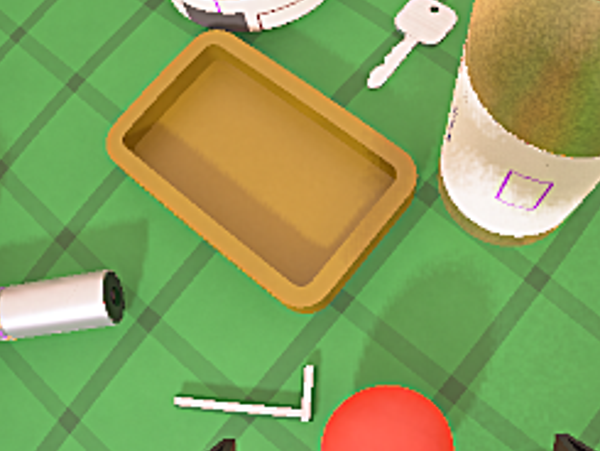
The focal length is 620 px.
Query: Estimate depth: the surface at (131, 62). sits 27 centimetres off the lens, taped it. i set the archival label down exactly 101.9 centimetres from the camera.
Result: 27 centimetres.
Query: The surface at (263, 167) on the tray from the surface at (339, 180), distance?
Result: 3 centimetres.
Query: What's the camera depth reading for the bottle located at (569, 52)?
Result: 11.7 centimetres.
